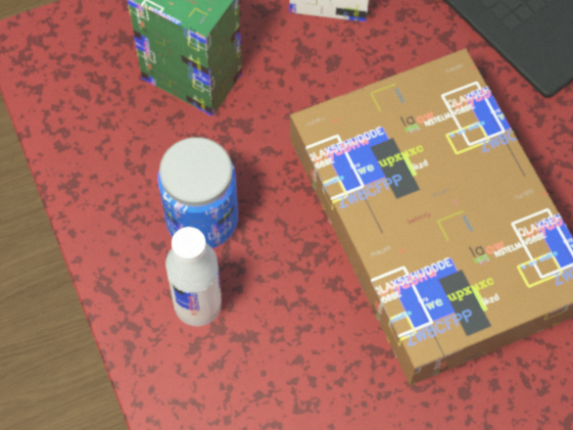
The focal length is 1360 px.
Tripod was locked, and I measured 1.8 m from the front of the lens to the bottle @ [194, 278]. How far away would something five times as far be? That comes to 9 m.
